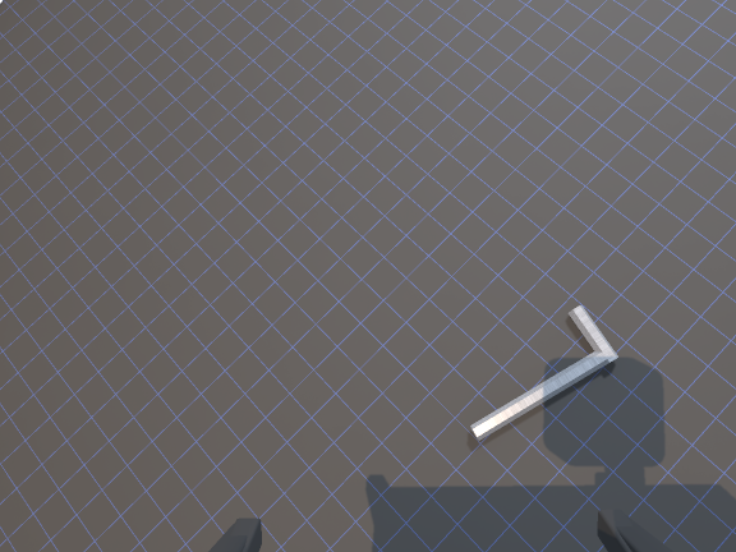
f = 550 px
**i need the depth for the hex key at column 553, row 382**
The hex key at column 553, row 382 is at a depth of 26.3 centimeters.

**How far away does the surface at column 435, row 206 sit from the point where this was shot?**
The camera depth at the surface at column 435, row 206 is 30.8 centimeters.

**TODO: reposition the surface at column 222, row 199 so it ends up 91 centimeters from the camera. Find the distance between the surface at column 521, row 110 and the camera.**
In camera coordinates, the surface at column 521, row 110 has a depth of 31.6 centimeters.

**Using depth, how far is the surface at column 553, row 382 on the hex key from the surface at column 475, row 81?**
The segment joining the surface at column 553, row 382 on the hex key and the surface at column 475, row 81 has a length of 18.3 centimeters.

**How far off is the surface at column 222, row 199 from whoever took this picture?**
Relative to the camera, the surface at column 222, row 199 sits at a depth of 33.3 centimeters.

